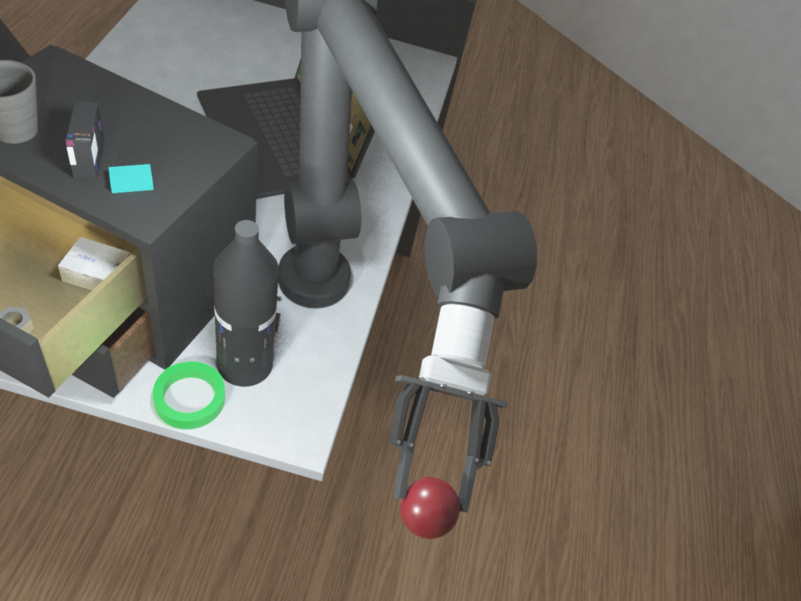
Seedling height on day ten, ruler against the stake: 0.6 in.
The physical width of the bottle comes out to 3.3 in.
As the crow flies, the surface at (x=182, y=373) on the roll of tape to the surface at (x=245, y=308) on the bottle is 8.2 in.
